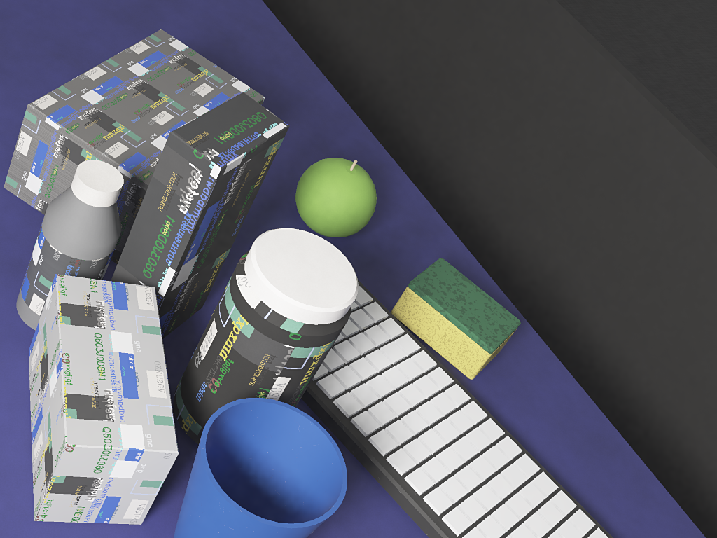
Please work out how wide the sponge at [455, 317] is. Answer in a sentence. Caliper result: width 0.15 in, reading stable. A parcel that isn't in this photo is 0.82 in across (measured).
It looks closer to 3.6 in, so I'd double-check that 0.15 in.
